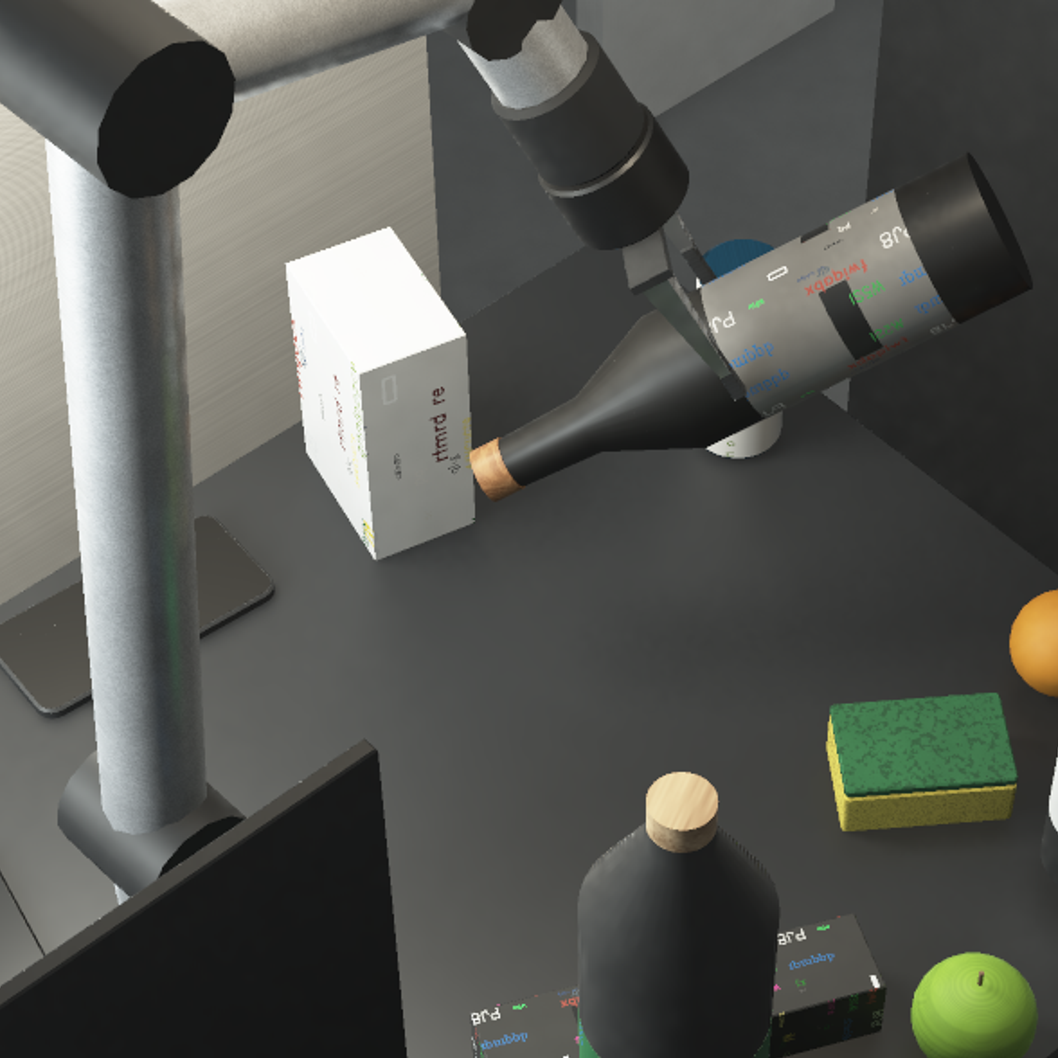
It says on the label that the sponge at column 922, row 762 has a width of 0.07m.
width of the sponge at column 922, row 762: 0.07m.
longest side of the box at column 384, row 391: 0.19m.
